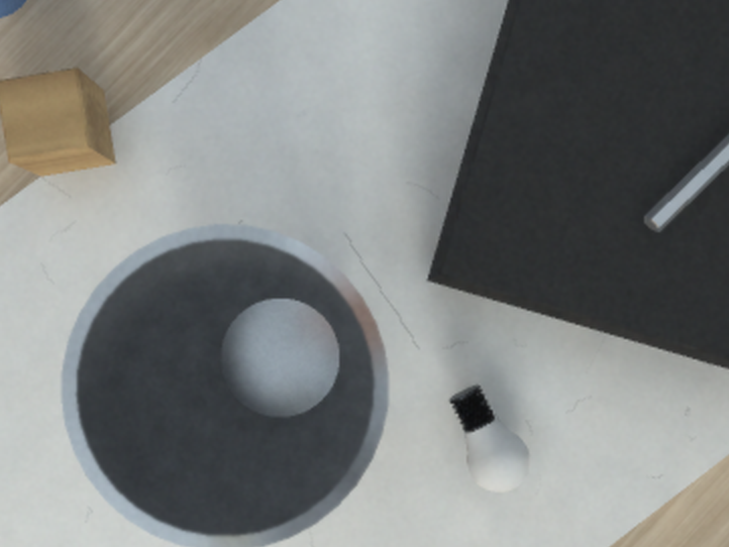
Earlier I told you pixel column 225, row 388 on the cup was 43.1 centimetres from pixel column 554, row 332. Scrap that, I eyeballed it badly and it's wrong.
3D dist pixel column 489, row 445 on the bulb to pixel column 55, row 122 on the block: 17 centimetres
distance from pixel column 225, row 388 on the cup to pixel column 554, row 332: 11.4 centimetres
